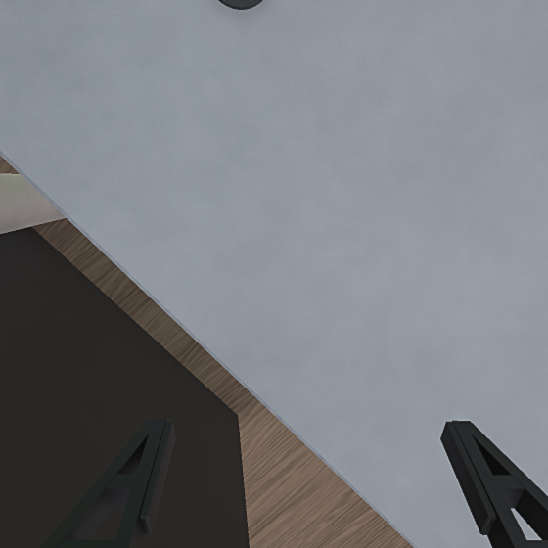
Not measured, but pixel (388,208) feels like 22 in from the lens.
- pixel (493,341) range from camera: 7 in
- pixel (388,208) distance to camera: 6 in
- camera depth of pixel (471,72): 6 in
